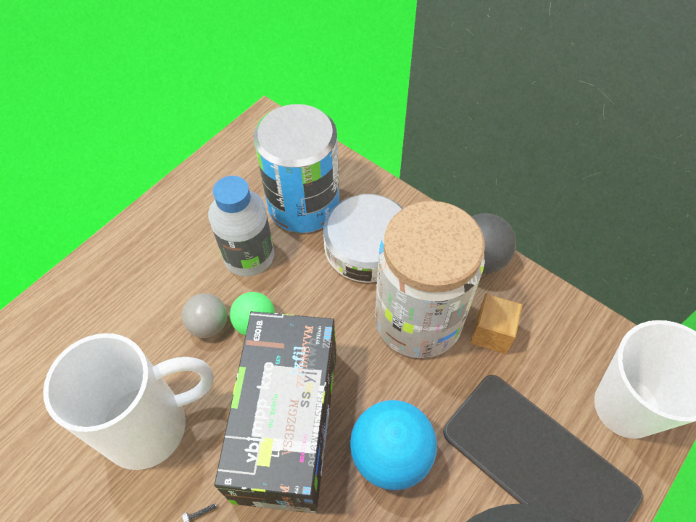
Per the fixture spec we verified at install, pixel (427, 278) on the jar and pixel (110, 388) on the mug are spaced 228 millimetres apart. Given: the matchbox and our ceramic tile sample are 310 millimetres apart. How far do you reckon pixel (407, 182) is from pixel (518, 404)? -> 650 millimetres
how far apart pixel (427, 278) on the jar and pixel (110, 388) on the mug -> 228 millimetres
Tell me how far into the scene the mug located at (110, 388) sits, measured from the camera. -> 416 millimetres
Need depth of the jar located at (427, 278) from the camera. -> 359 millimetres
